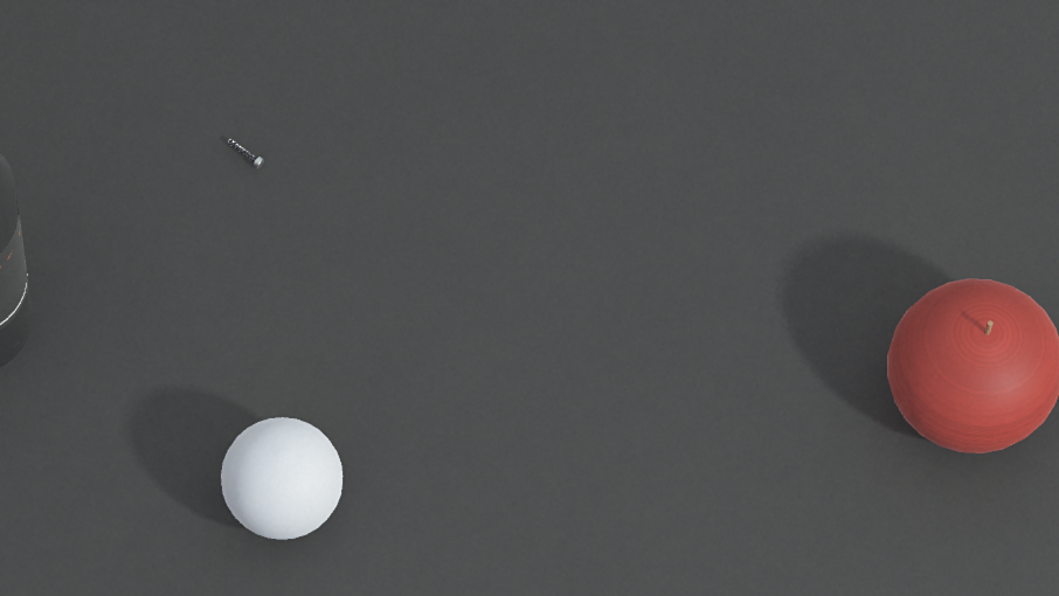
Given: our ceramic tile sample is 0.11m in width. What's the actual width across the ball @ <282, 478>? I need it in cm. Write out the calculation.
Depth: about 202.7 cm
Edges: (221, 478), (341, 478)
Apparent size = 341 - 221 = 120 px
Focal length: about 4390 px
True size = depth * apparent size / focal length = 202.7 * 120 / 4390 = 5.5 cm
